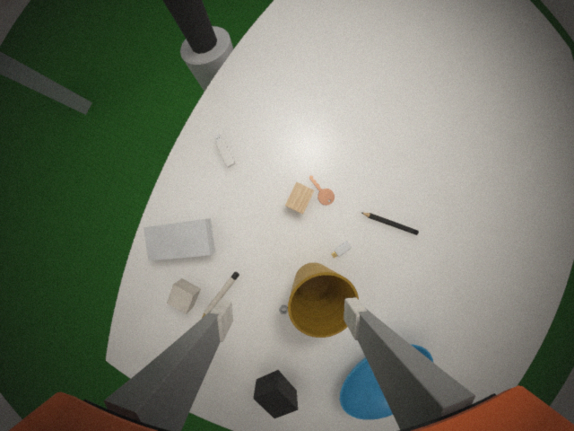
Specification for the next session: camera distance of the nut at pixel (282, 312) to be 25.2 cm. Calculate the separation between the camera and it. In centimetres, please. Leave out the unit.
34.9
